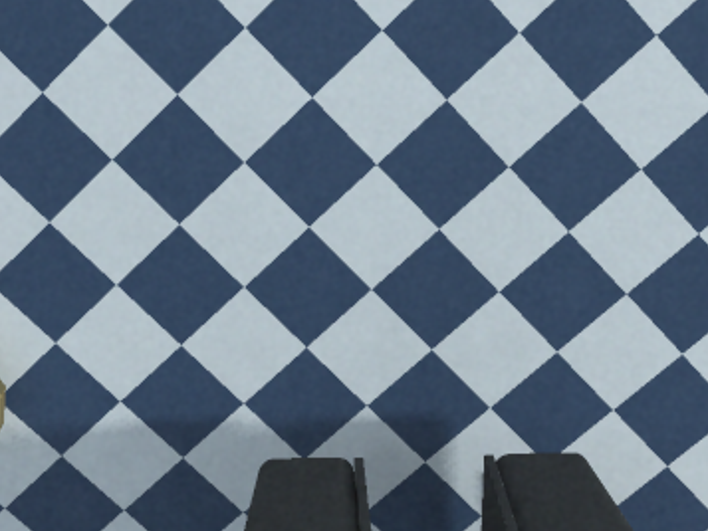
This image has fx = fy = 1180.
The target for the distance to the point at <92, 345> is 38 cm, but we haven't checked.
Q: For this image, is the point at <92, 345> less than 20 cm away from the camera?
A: yes
